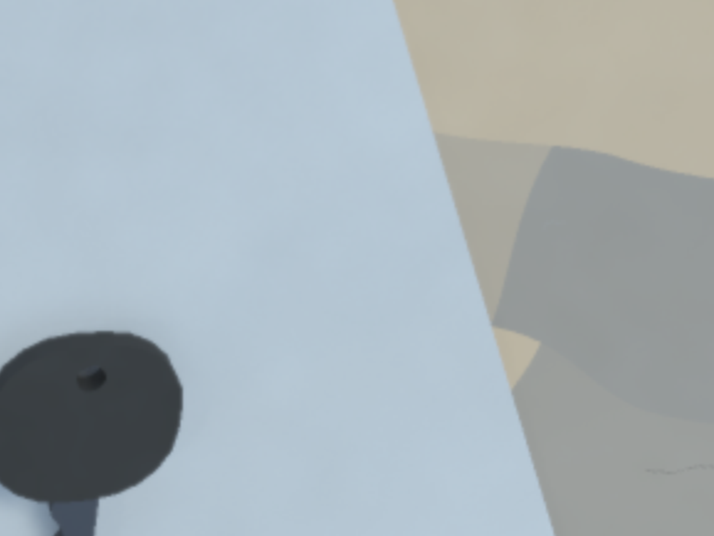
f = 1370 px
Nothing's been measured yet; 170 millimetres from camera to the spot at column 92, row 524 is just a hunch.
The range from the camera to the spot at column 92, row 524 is 191 millimetres.
